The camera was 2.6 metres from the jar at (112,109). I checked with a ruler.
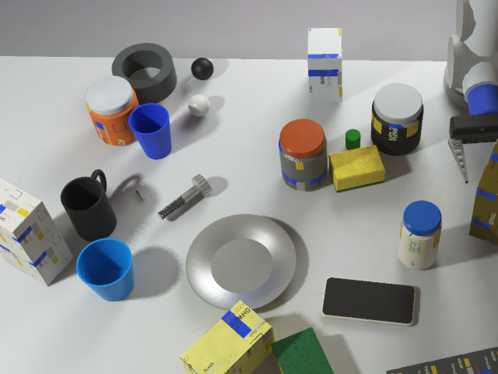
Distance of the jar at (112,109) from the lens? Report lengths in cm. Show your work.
Depth ≈ 260.0 cm, as given
Answer: 260.0 cm
